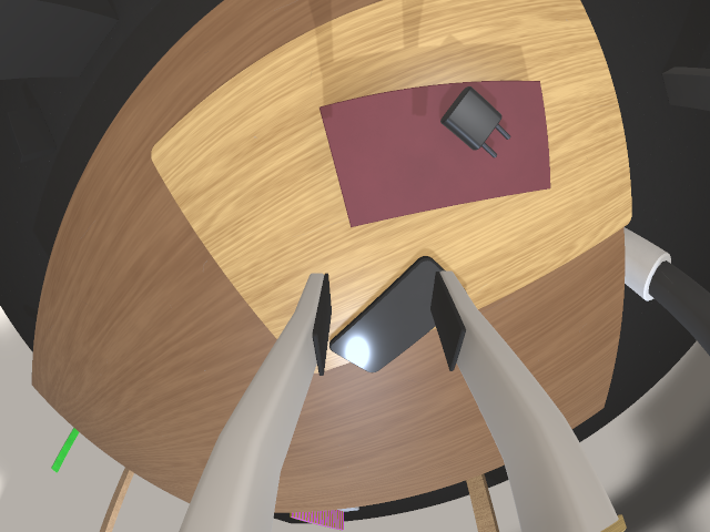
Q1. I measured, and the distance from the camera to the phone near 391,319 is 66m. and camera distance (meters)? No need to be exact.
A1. That 66m doesn't fit this picture. I'd estimate 0.28m.

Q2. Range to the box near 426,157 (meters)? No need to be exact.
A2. I'd say 0.19m.

